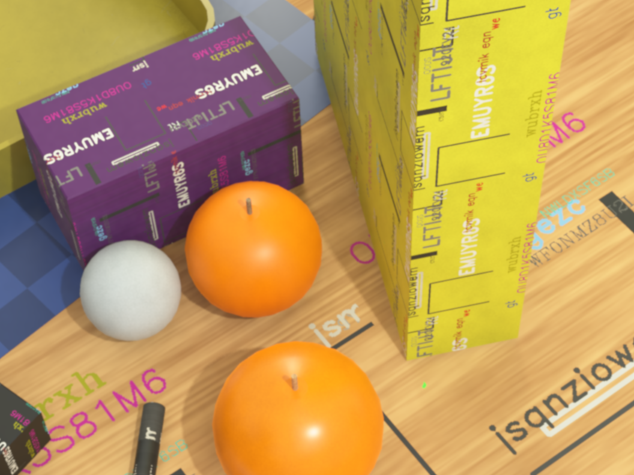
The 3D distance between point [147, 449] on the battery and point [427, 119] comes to 21.8 cm.
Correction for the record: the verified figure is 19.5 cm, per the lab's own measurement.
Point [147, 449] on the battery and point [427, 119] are 19.5 cm apart.
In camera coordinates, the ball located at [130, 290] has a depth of 62.9 cm.
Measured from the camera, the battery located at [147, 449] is 62.1 cm away.
